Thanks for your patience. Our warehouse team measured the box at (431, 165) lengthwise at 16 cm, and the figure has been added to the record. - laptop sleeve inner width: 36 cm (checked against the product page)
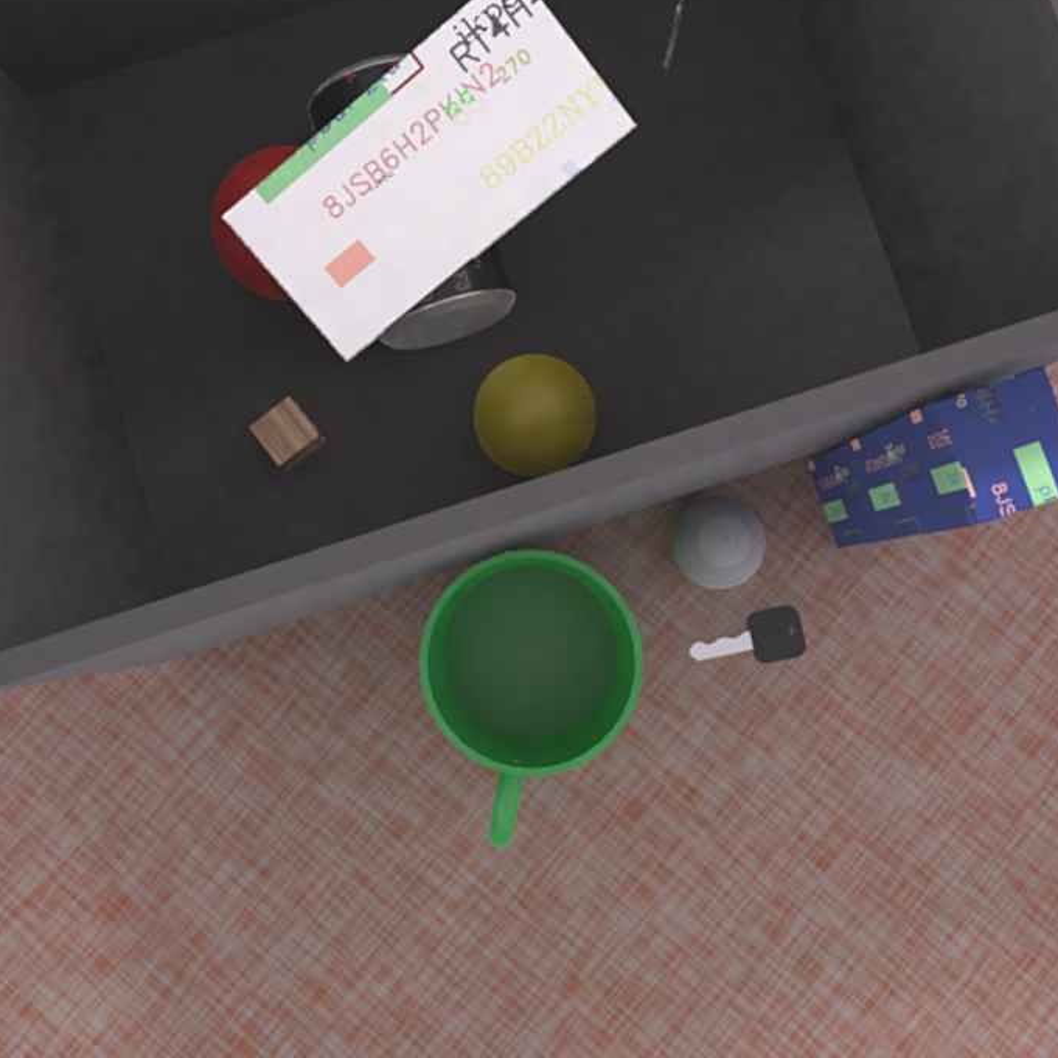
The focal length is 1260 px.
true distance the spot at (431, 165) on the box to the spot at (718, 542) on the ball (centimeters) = 27.3
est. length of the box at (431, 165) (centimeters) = 16
